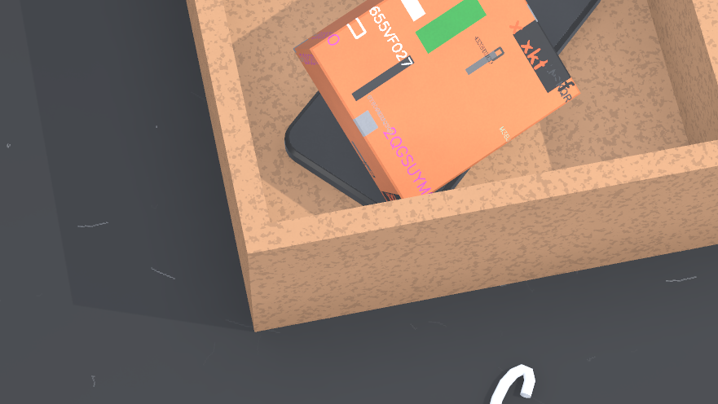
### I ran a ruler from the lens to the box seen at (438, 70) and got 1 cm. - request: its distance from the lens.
About 1.037 metres, going by the photo. Is 1 cm a typo?

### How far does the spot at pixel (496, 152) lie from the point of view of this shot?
1.084 metres

